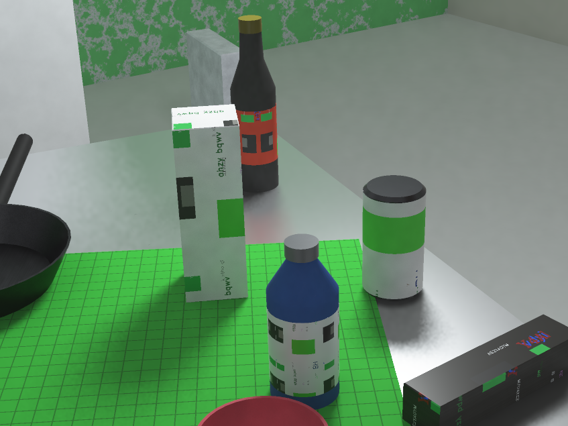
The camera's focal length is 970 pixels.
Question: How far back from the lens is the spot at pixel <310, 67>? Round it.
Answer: Around 436 cm.

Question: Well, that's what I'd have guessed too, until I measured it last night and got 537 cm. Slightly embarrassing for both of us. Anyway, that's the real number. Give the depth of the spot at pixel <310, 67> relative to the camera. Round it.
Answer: 537 cm.

